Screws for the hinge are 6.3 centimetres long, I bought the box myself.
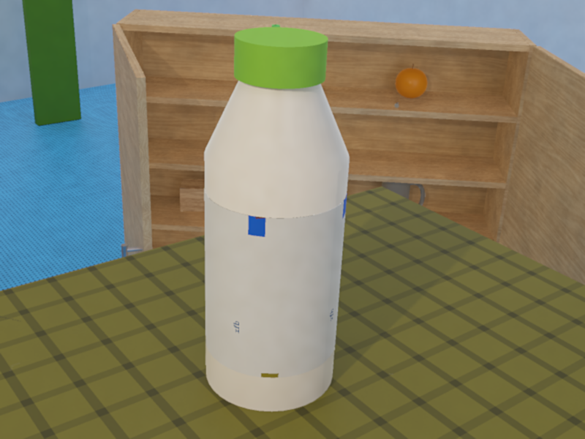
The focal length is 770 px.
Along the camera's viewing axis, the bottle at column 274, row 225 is 24.7 centimetres out.
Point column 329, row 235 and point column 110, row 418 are 10.2 centimetres apart.
